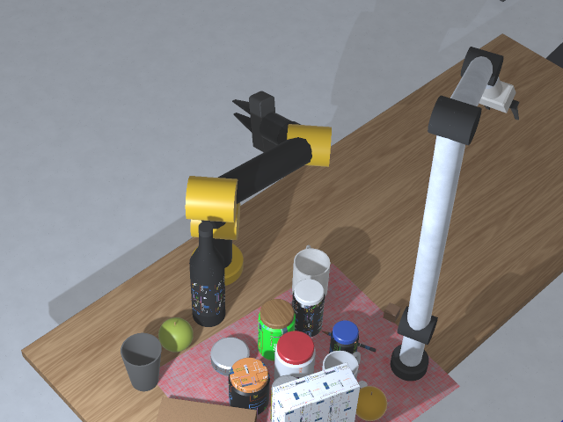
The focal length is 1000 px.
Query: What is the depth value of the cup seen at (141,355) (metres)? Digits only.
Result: 2.16
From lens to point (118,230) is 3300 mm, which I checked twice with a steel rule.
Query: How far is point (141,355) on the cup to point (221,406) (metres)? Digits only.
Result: 0.21
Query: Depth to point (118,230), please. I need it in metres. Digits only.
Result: 3.3
